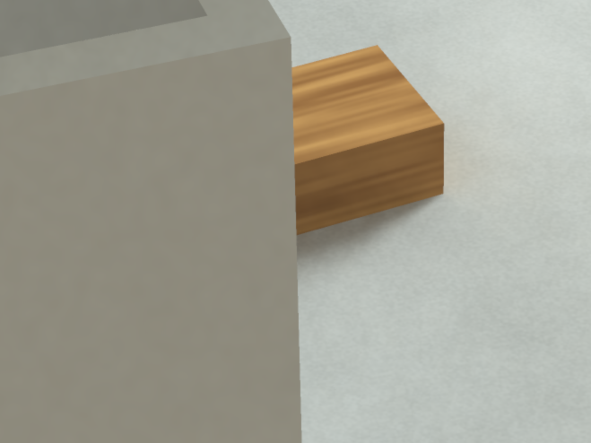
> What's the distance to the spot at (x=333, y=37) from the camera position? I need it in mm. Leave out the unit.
530
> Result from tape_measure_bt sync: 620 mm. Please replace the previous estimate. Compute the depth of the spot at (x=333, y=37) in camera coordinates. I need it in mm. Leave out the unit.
620
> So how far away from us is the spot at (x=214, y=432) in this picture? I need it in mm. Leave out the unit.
281
